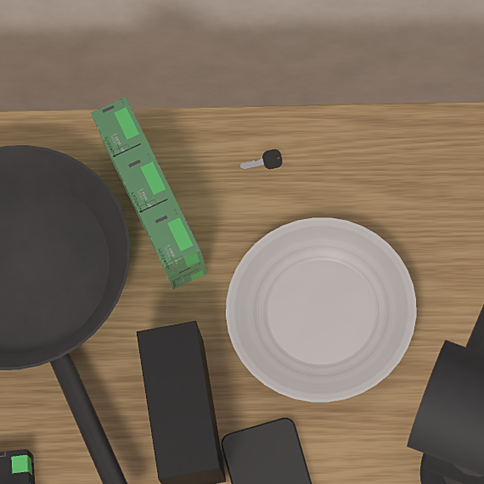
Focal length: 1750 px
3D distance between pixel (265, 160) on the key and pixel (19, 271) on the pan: 0.28 meters
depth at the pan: 1.83 meters
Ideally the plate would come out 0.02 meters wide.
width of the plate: 0.19 meters
